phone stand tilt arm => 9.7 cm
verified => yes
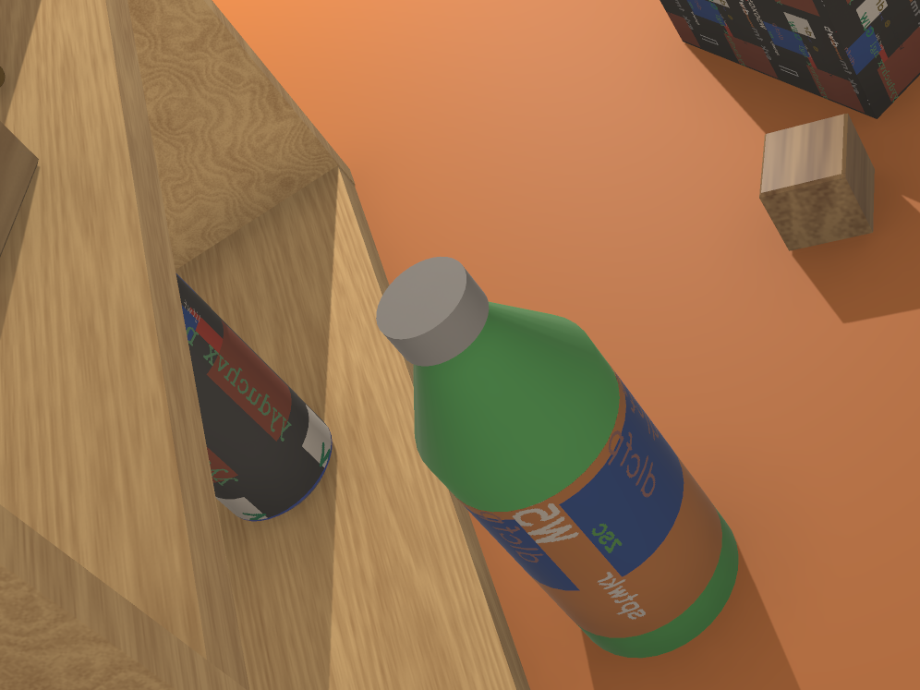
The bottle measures 6.2 cm across.
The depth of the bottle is 45.8 cm.
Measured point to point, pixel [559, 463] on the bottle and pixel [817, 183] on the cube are 18.8 cm apart.
